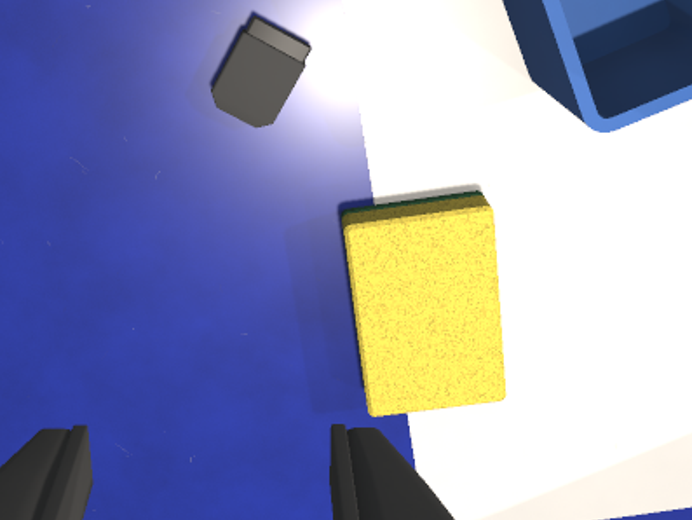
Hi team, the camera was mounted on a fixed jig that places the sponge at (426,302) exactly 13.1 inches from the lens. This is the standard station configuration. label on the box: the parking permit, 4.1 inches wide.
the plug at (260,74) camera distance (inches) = 11.8
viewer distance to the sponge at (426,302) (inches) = 13.1
